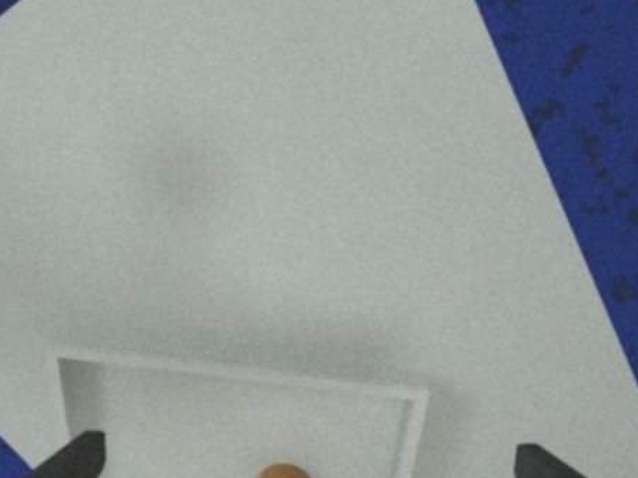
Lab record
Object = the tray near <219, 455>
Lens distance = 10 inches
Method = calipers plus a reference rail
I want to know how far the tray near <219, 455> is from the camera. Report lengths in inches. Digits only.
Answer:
10
